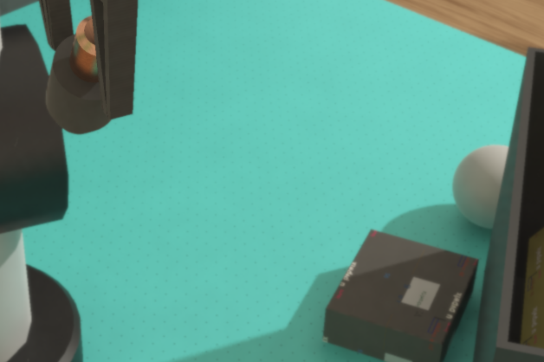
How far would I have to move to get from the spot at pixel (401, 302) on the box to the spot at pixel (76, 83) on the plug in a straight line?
49.7 centimetres.
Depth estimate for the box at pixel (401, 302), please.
69.3 centimetres.
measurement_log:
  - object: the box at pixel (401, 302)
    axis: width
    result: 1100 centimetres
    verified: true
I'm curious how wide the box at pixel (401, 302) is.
That 1100 centimetres doesn't fit this picture. I'd estimate 7.5 centimetres.
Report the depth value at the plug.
23.3 centimetres.
